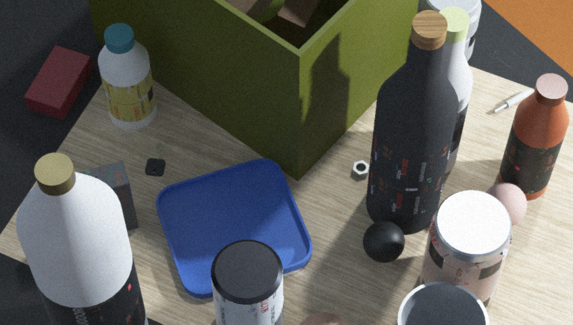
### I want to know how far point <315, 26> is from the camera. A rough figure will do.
55 inches

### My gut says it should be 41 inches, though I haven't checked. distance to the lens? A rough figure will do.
55 inches

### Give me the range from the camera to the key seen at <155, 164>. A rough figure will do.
51 inches

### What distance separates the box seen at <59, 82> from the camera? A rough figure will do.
53 inches

